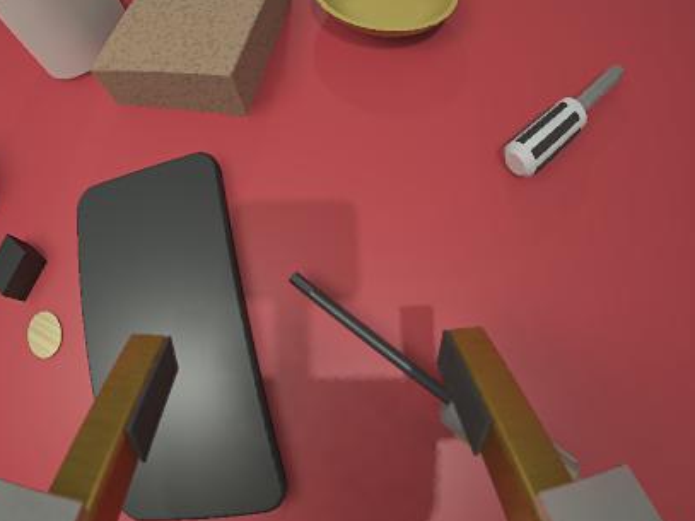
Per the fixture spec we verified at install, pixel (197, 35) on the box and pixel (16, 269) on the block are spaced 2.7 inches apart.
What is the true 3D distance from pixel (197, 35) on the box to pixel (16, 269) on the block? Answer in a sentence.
It's 2.7 inches, as stated.
